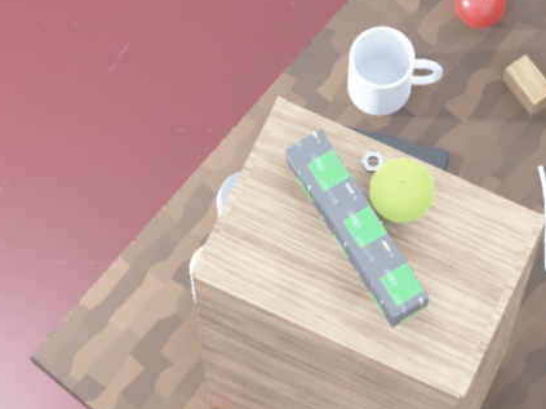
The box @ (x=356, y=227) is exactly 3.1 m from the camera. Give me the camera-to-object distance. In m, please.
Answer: 3.1 m, going by the figure you gave.
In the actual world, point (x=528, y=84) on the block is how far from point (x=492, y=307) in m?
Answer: I get 0.78 m.
